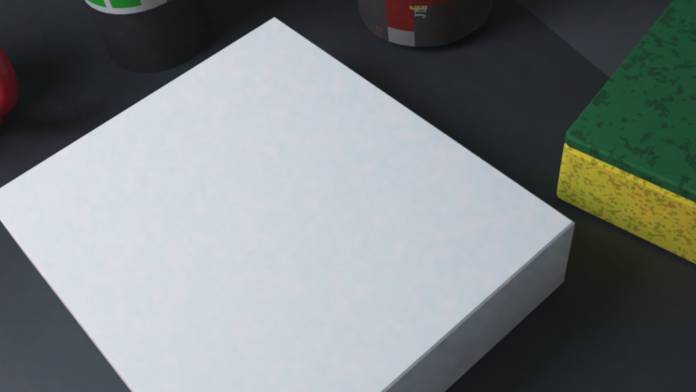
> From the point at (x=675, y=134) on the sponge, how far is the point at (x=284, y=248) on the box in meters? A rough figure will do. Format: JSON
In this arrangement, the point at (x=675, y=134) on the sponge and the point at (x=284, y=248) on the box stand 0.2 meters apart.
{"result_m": 0.2}
